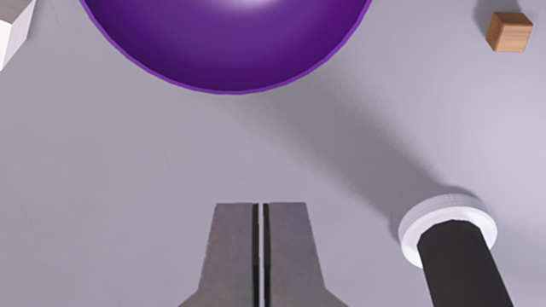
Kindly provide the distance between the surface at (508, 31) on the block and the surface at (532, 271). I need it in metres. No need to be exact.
0.31
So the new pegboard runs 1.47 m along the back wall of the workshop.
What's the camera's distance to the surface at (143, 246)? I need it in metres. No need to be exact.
0.54
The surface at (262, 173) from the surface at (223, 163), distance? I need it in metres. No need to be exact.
0.04
